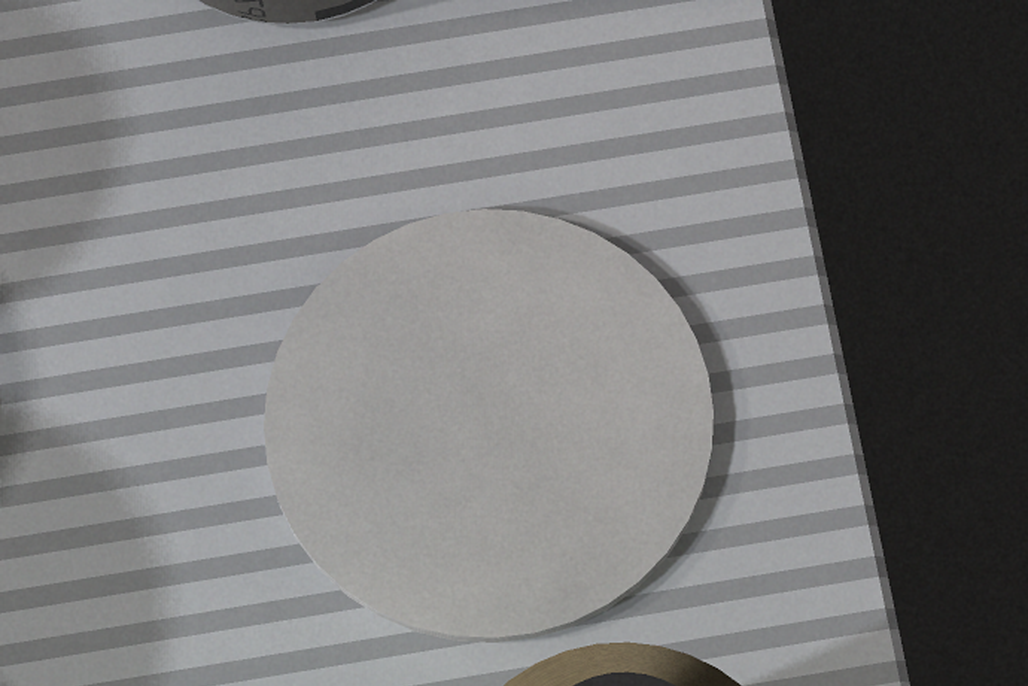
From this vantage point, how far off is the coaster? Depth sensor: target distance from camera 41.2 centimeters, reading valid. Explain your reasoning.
Depth ≈ 41.2 cm (your figure)
Answer: 41.2 cm
